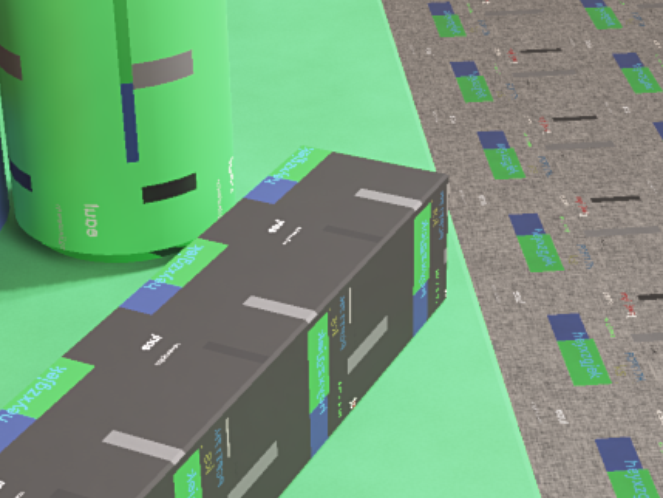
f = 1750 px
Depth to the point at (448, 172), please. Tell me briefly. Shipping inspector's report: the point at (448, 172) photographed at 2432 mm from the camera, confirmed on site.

It's 2432 mm, as stated.

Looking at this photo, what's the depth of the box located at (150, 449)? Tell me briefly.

Depth: 354 mm.

